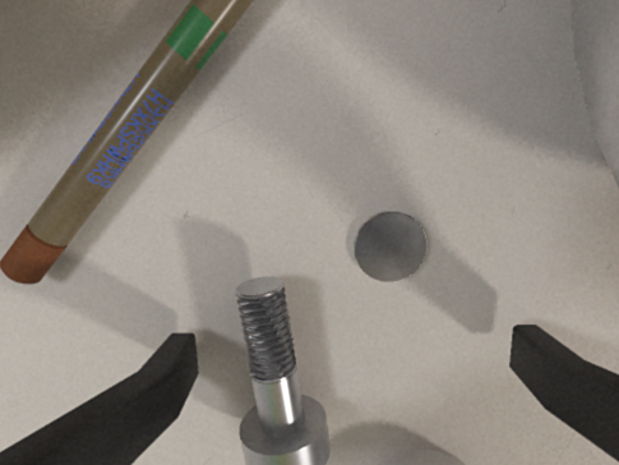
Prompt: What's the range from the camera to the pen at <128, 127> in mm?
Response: I'd estimate 94 millimeters.

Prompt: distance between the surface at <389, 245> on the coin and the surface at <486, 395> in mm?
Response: I'd say 56 millimeters.

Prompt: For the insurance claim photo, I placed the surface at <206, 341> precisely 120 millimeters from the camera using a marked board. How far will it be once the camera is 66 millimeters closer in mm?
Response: It works out to 54 millimeters.

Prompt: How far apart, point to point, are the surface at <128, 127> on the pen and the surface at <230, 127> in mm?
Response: Straight line: 23 millimeters.

